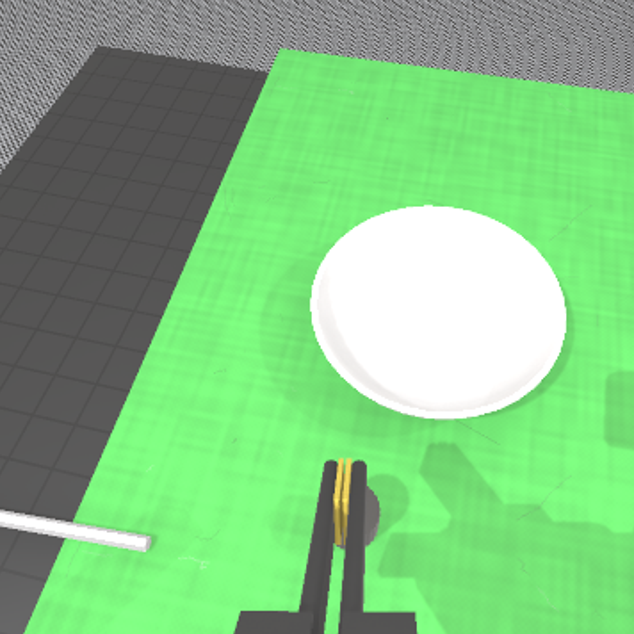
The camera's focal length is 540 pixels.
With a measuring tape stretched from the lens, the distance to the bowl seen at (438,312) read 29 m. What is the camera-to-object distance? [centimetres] Roughly 28.6 centimetres. The 29 m figure must have the wrong number or unit.
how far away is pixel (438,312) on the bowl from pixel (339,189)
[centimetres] Approx. 10.9 centimetres.
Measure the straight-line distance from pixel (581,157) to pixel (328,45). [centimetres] Approx. 141.9 centimetres.
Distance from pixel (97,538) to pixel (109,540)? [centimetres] Approx. 0.6 centimetres.
